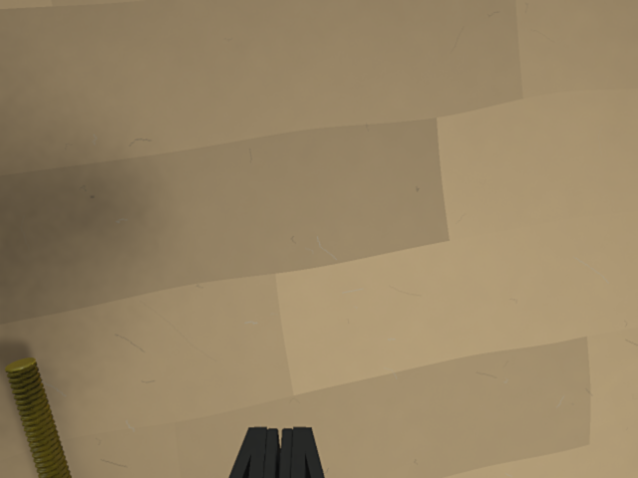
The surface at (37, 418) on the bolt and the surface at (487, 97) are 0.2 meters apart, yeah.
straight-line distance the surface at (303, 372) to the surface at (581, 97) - 0.156 meters
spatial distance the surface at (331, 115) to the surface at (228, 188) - 0.046 meters
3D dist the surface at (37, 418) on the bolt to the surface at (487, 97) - 0.2 meters
